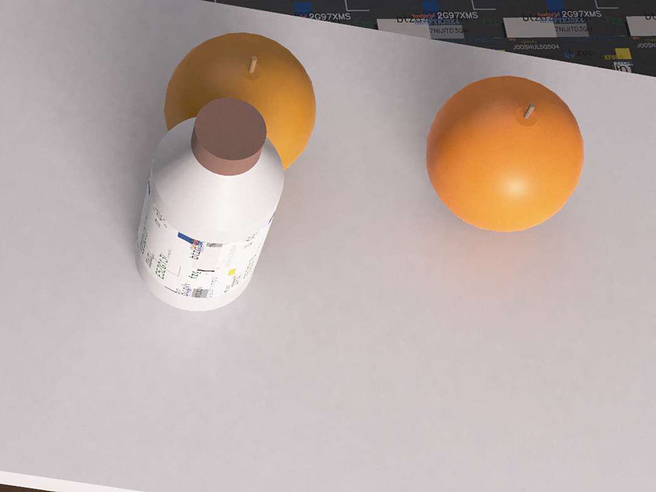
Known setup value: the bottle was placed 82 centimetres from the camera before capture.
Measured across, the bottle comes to 6.7 centimetres.
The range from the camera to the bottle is 82 centimetres.
